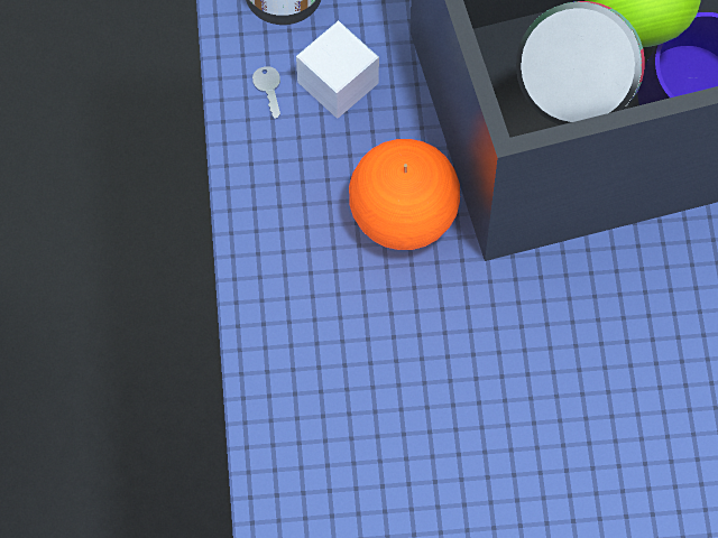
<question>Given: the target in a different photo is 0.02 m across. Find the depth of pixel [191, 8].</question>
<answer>2.52 m</answer>
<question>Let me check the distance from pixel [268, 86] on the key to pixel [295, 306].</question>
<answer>0.18 m</answer>
